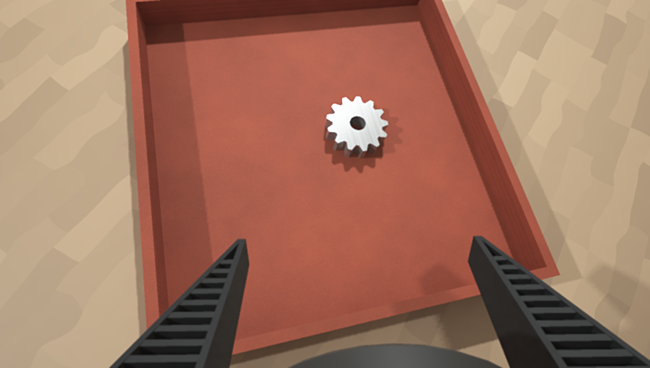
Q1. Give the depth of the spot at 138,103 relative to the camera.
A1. 7.4 inches

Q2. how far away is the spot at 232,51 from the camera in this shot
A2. 9 inches

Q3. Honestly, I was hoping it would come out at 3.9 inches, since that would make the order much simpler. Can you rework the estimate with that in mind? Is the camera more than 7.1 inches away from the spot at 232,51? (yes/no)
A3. Yes

